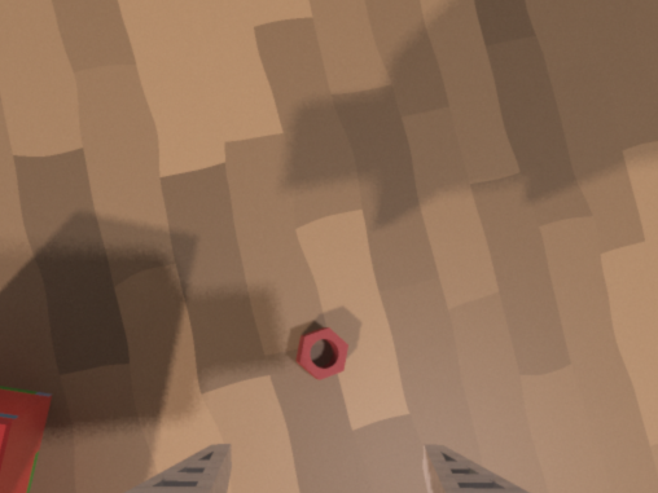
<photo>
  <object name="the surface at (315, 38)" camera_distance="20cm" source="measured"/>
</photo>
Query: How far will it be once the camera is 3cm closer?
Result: 17cm
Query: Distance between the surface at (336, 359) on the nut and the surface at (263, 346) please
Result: ~2.1cm
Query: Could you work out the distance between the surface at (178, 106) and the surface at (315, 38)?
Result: ~4.7cm
